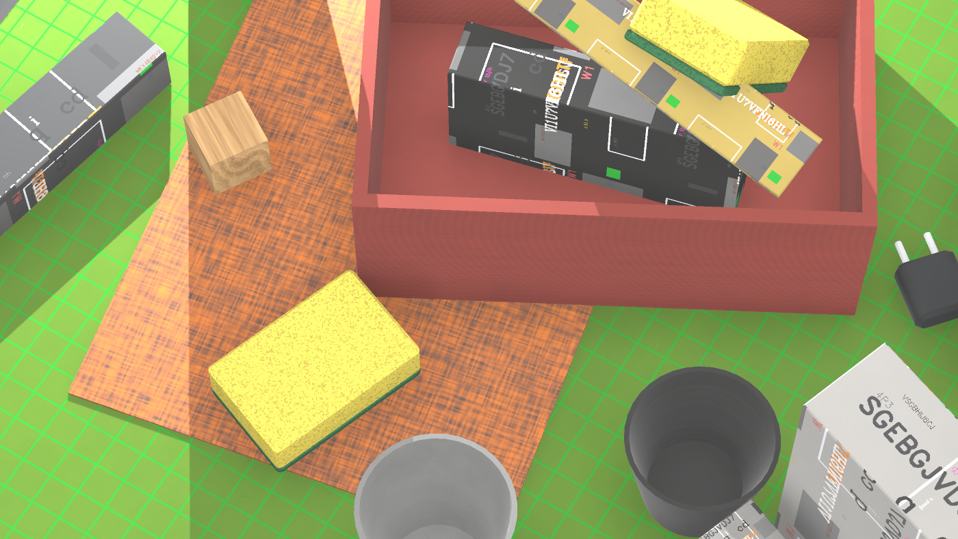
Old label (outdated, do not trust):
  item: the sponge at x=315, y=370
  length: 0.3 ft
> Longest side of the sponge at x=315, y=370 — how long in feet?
I'd say 0.4 ft.
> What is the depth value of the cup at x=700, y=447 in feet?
It's roughly 5.9 ft from the lens.
